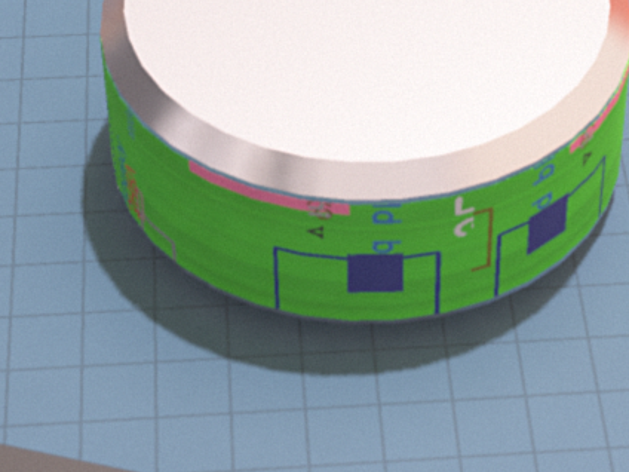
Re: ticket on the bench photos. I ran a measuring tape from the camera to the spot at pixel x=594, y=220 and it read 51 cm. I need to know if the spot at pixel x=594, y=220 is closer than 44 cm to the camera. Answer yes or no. No
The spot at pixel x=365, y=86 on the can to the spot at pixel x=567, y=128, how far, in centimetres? About 4 cm
